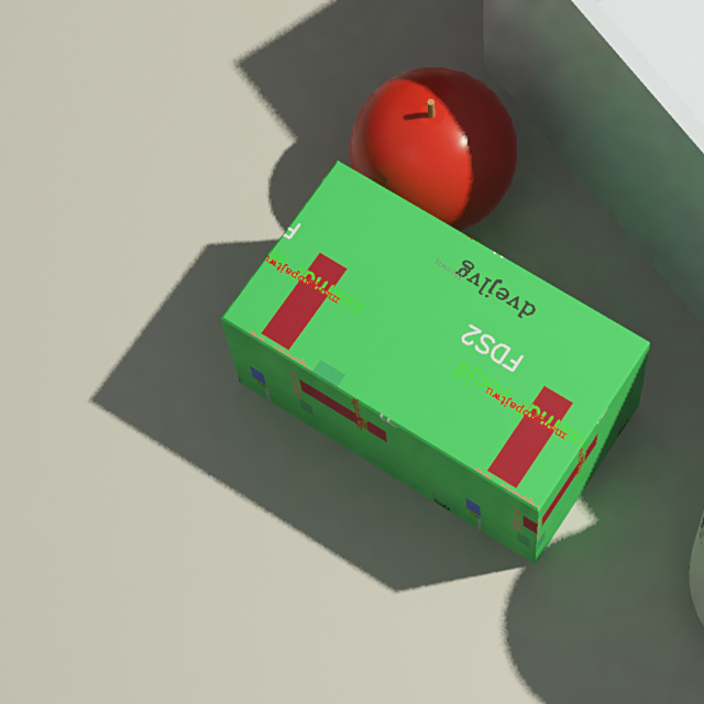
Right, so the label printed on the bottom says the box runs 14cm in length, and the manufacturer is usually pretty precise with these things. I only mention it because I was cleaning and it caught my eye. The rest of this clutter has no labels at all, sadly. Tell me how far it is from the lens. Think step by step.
Actual size: about 14.0 cm (as stated)
Edges: (268, 254), (602, 459)
Apparent size = sqrt((602 - 268)^2 + (459 - 254)^2) = 392 px
Focal length: about 2210 px
Depth = focal length * actual size / apparent size = 2210 * 14.0 / 392 = 78.9 cm
